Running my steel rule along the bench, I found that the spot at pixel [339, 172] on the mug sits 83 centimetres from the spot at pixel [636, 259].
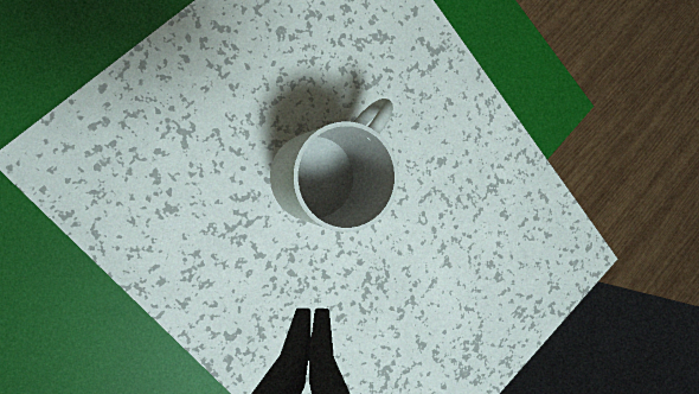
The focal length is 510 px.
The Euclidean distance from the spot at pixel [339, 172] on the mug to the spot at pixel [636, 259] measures 83 centimetres.
